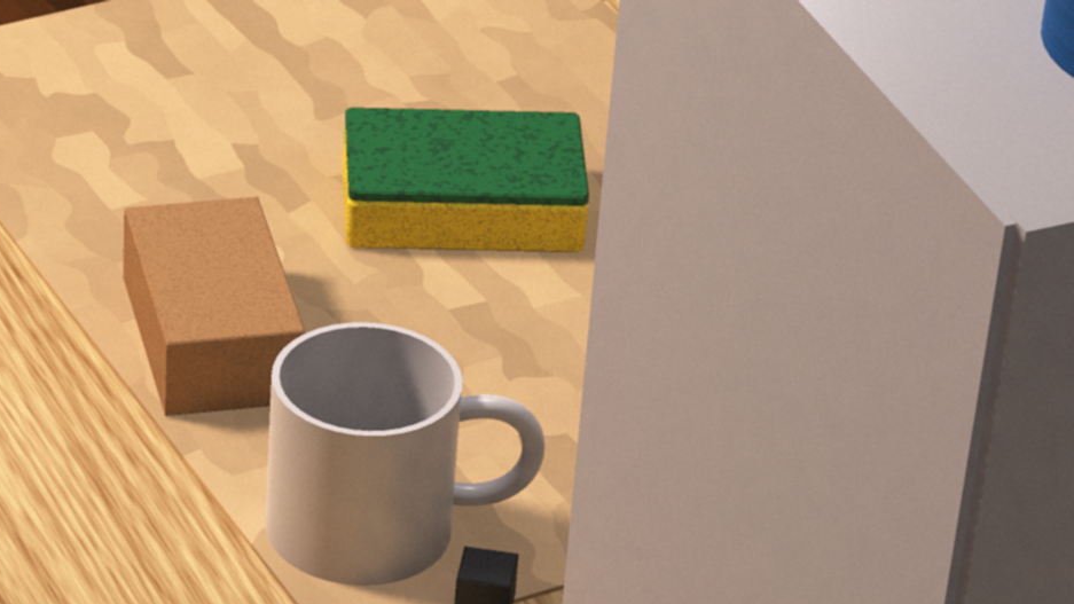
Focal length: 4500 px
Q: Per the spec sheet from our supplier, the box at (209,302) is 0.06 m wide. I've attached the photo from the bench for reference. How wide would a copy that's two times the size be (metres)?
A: 0.12
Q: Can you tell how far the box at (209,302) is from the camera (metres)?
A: 1.73
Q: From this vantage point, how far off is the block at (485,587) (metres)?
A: 1.62
